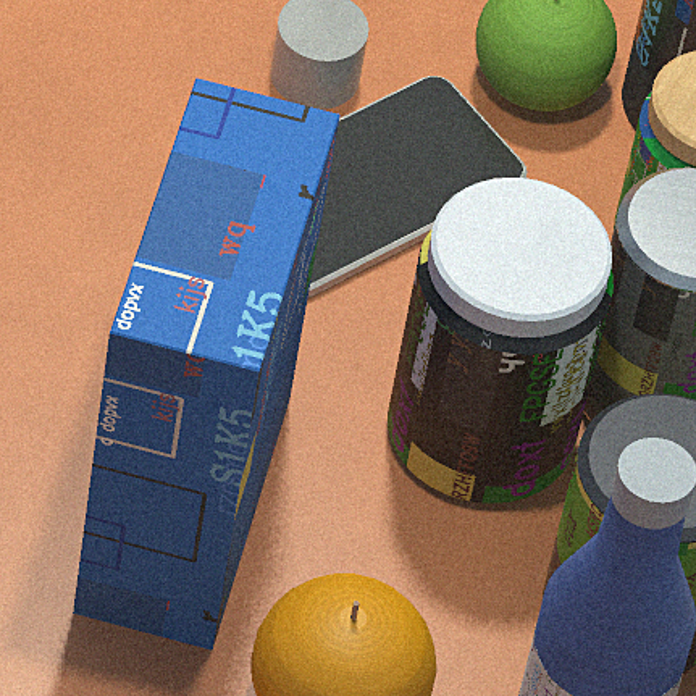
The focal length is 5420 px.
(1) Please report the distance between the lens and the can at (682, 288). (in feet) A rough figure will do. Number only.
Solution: 7
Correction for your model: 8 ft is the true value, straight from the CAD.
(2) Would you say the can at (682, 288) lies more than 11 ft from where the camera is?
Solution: no
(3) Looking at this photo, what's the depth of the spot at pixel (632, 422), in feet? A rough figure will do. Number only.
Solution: 8
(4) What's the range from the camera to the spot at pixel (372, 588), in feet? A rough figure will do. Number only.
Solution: 8
